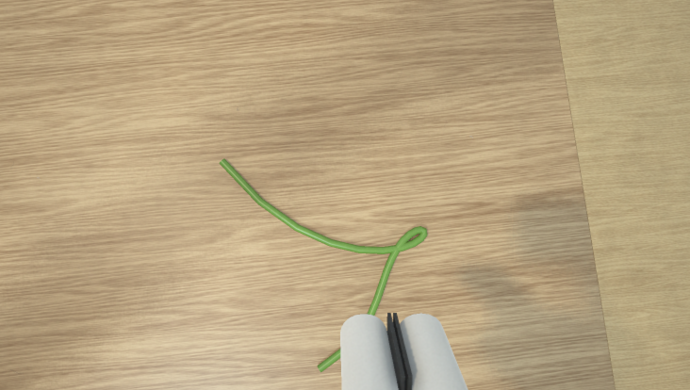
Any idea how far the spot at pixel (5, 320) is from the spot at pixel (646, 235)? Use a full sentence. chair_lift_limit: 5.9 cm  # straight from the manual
In the real scene, the spot at pixel (5, 320) and the spot at pixel (646, 235) are separated by 135.1 cm, point to point.
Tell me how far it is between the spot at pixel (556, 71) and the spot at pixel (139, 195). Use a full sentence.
The Euclidean distance from the spot at pixel (556, 71) to the spot at pixel (139, 195) measures 36 cm.
